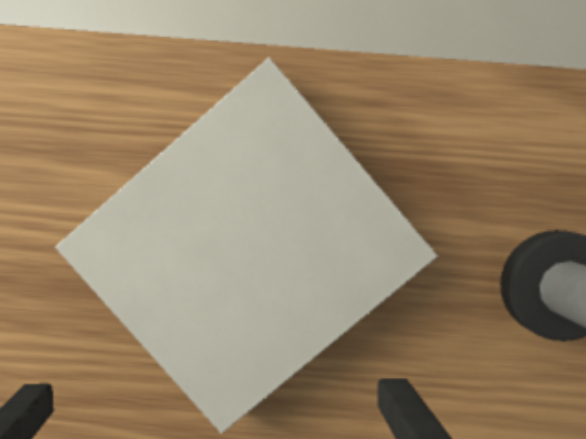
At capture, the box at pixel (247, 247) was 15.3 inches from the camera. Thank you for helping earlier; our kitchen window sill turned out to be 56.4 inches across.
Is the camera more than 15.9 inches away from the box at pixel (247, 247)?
no
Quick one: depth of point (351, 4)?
46.8 inches
